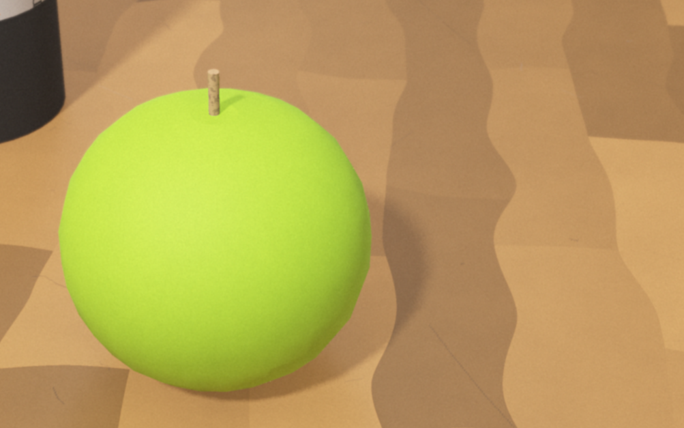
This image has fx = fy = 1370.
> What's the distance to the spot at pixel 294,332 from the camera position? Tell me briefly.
Estimated at 294 millimetres.
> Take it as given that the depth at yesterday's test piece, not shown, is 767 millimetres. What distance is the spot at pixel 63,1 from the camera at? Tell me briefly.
Roughly 497 millimetres.
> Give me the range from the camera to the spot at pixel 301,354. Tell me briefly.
301 millimetres.
